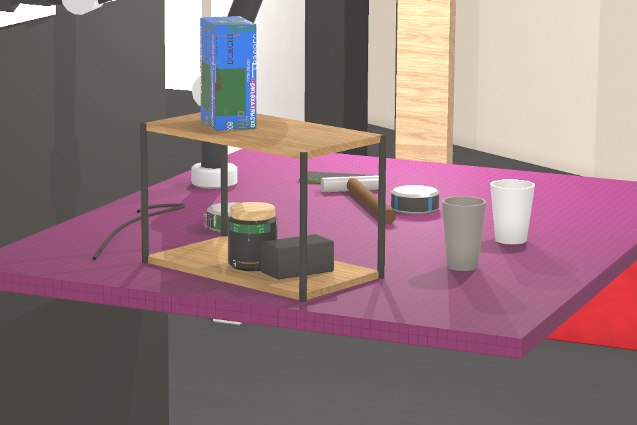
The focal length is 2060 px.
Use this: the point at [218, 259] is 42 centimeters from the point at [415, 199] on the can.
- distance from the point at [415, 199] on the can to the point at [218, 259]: 42 centimeters
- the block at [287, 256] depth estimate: 268 centimeters
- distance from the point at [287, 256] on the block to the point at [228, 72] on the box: 25 centimeters
